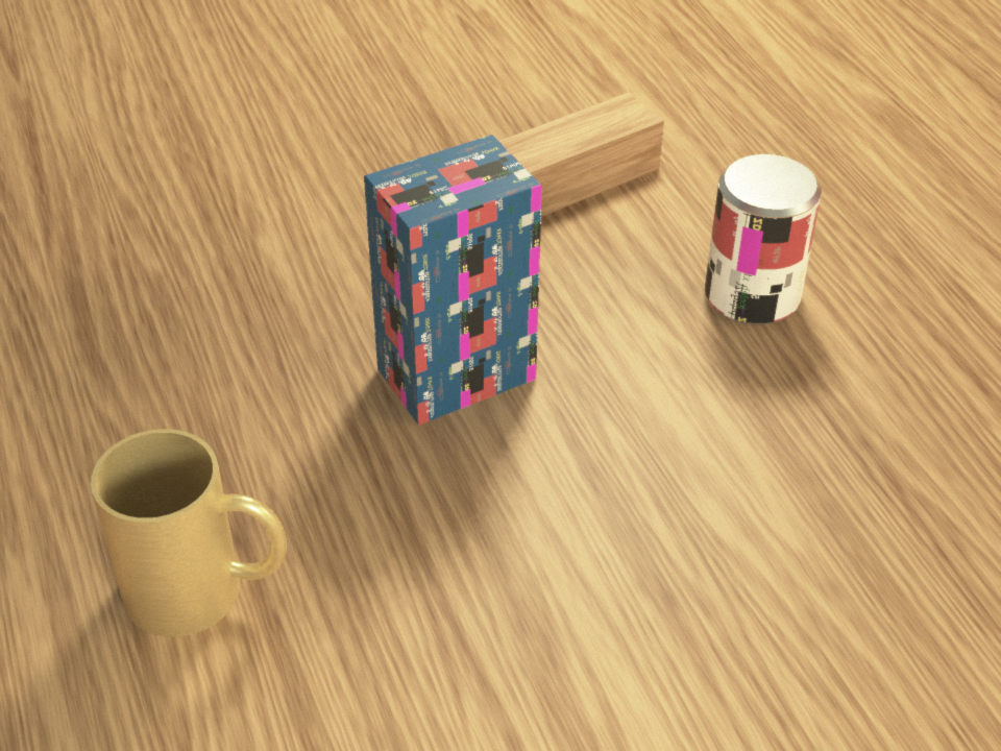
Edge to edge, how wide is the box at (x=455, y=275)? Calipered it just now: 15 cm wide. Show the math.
Actual size = 15.0 cm, as given
Answer: 15.0 cm
